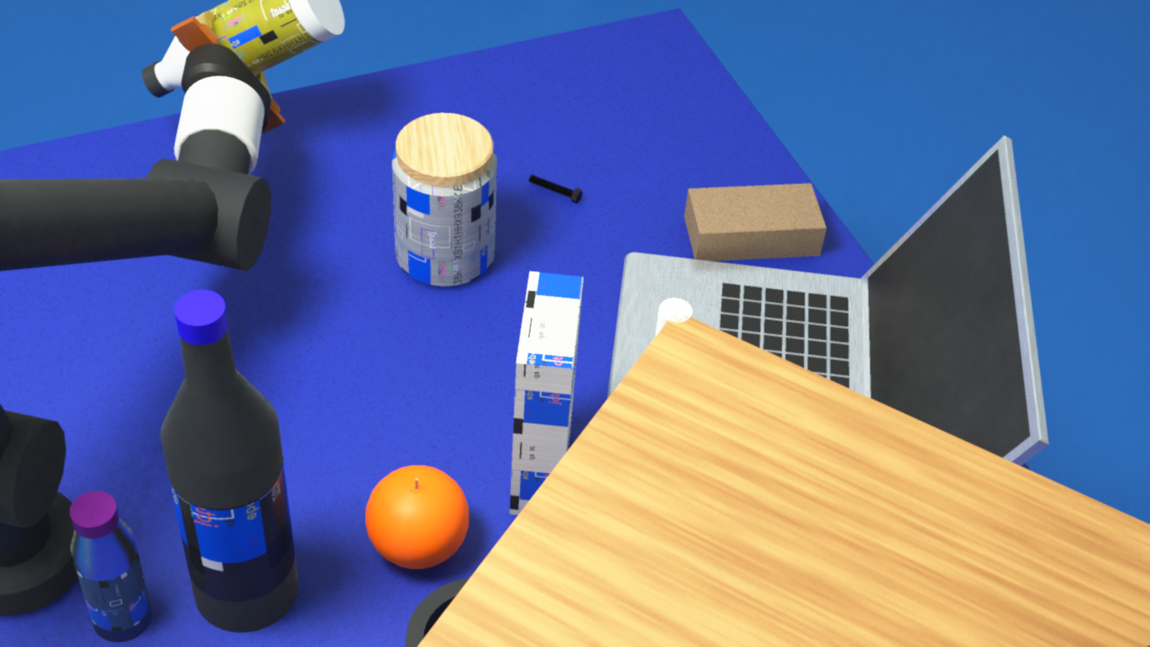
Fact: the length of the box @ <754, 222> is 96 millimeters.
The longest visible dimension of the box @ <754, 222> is 96 millimeters.
